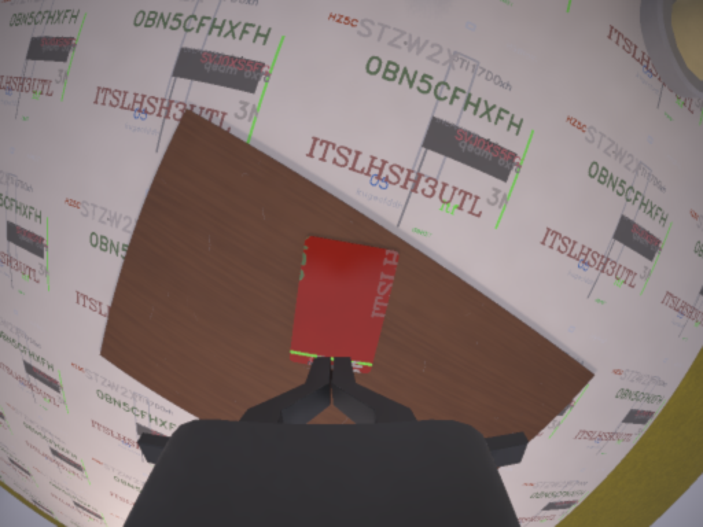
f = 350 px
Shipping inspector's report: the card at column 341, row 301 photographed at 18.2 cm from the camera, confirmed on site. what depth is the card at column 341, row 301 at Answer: 18.2 cm
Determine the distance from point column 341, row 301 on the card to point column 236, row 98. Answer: 11.6 cm
